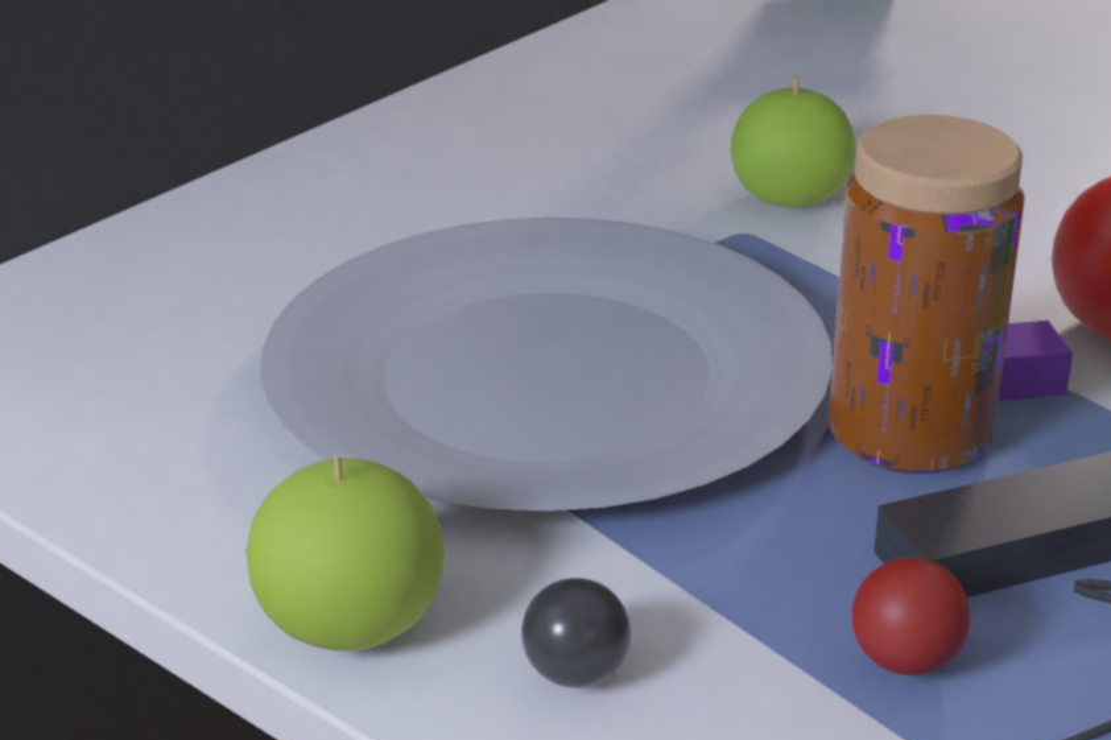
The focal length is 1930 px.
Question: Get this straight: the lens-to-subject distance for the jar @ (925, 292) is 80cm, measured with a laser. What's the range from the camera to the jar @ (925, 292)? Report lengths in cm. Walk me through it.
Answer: Distance from the camera ≈ 80.0 cm, as given
Answer: 80.0 cm
